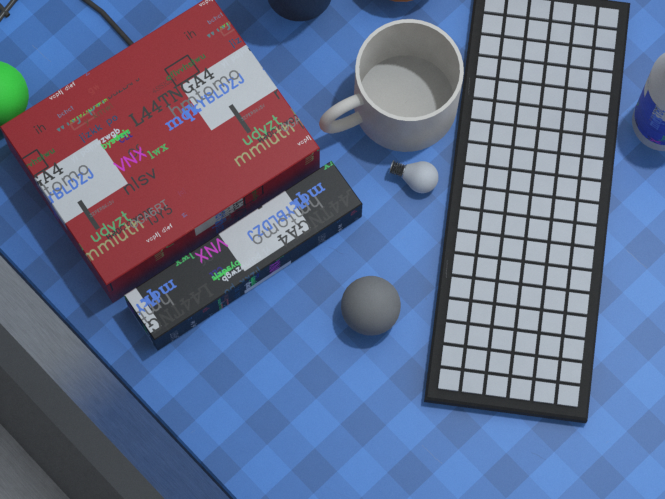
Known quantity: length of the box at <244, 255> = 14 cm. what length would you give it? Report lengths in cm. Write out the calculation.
Physical size = 14.0 cm (as stated)
Answer: 14.0 cm
